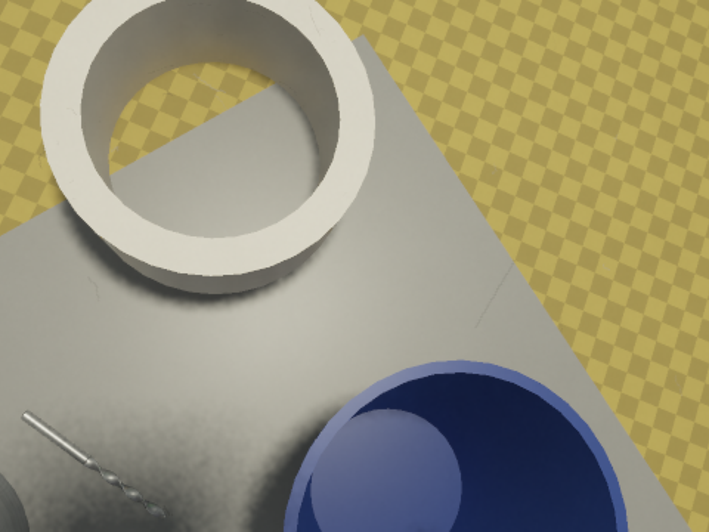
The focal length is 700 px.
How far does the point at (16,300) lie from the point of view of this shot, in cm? 23.5 centimetres
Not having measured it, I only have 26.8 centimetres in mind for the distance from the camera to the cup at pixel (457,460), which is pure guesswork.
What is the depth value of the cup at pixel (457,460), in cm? 24.9 centimetres
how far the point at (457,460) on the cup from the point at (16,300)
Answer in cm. 16.2 centimetres
